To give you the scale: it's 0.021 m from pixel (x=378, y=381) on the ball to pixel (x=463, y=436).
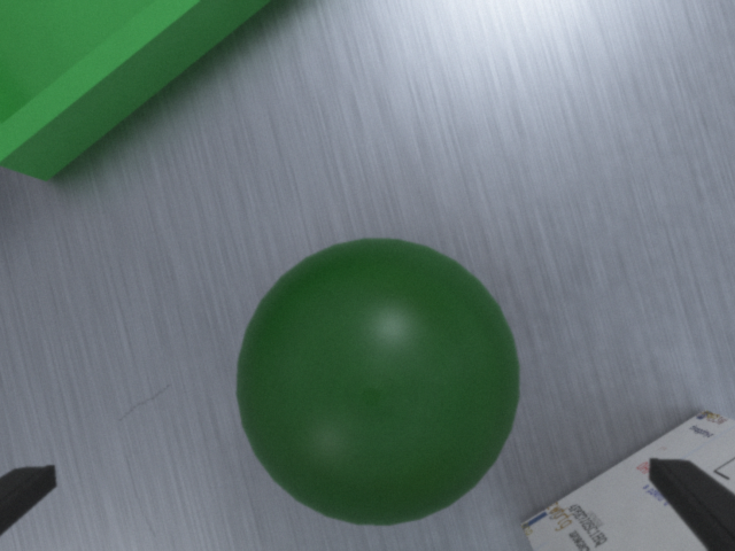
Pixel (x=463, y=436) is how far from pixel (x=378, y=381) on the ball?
0.021 m
